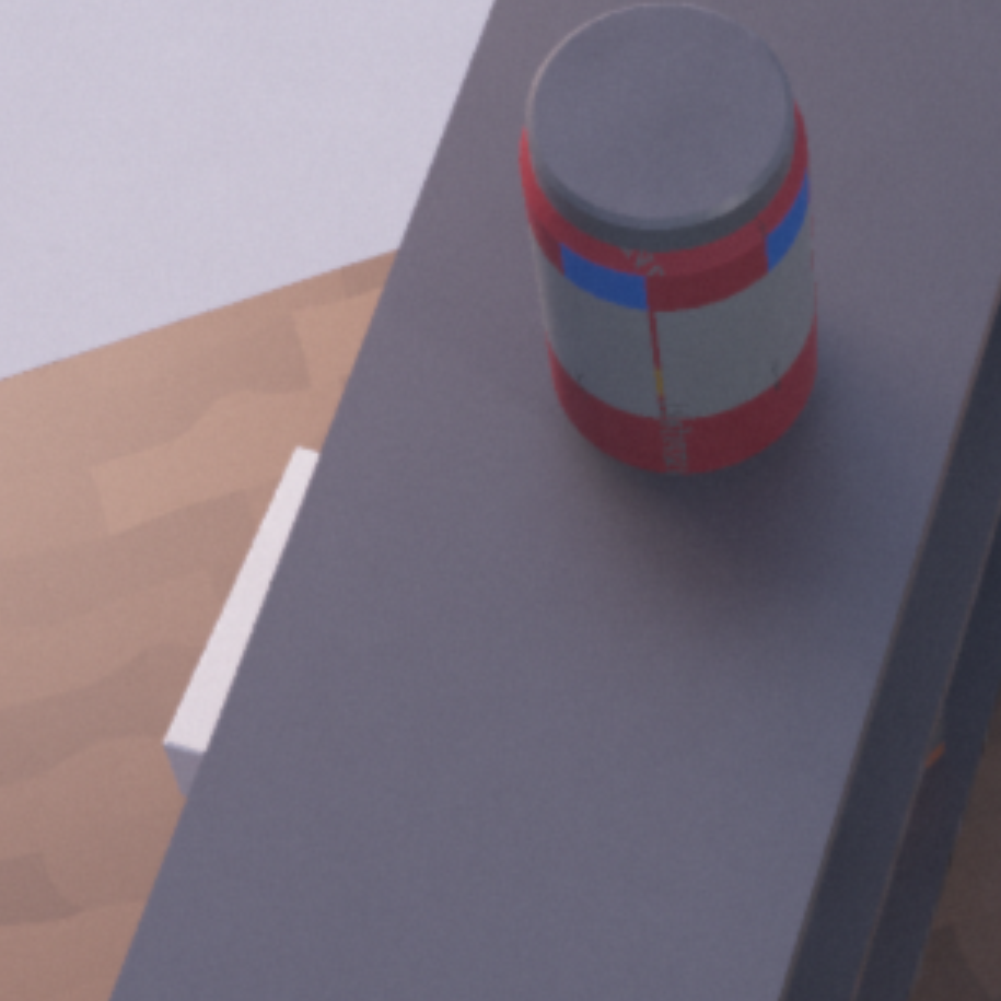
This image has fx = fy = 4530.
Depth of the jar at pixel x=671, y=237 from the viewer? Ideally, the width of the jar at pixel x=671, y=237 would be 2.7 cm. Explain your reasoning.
True span ≈ 7.1 cm
Edges: (534, 244), (809, 231)
Span in pixels = sqrt((809 - 534)^2 + (244 - 231)^2) = 275 px
Depth = focal length * true span / span in pixels = 4530 * 7.1 / 275 = 117.0 cm
